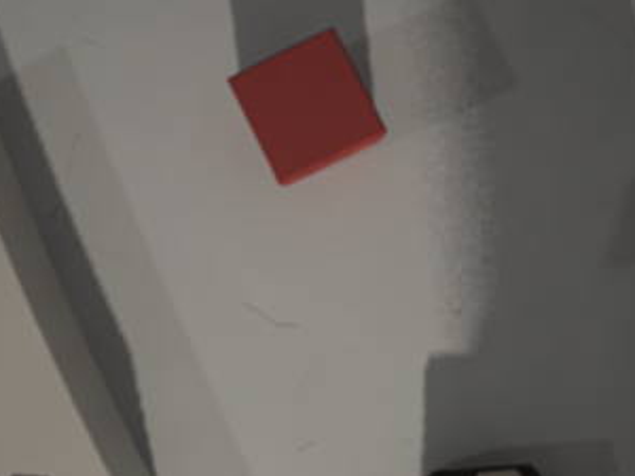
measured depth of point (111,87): 22.5cm
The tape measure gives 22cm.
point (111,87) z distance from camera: 22cm
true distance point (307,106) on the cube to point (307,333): 8.2cm
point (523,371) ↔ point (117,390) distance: 15.1cm
